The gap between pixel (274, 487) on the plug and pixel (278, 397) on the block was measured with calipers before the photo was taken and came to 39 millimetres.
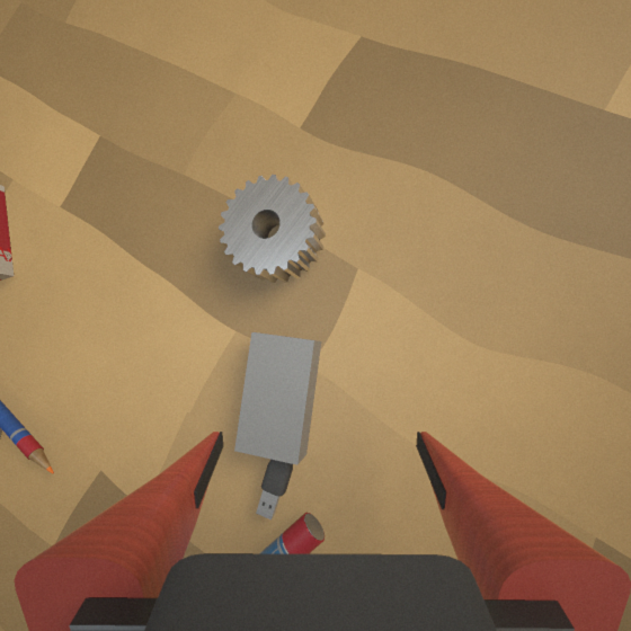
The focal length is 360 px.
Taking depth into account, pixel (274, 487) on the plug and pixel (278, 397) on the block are 39 millimetres apart.
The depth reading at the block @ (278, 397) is 150 millimetres.
